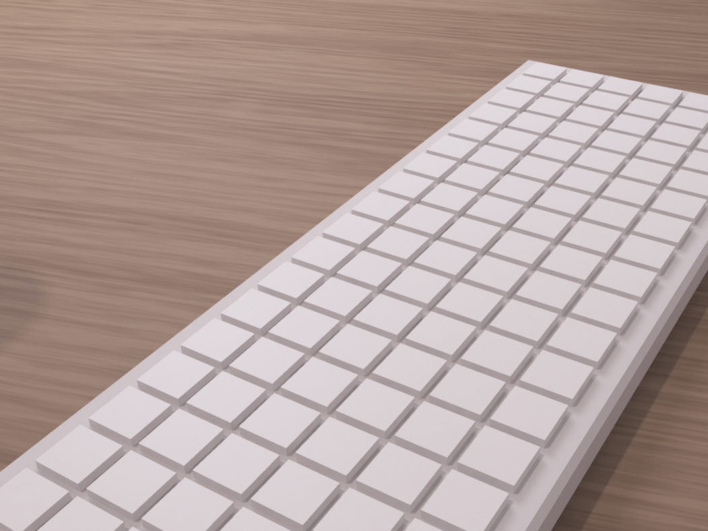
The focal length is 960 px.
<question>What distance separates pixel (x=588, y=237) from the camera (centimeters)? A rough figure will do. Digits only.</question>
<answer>34</answer>
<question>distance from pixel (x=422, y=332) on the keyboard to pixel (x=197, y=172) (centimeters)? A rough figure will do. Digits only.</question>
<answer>17</answer>
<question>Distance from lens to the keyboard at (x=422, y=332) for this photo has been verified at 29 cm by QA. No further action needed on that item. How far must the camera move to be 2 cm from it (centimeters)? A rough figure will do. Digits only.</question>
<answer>27</answer>
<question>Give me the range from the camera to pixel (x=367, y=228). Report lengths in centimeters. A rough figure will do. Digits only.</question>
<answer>34</answer>
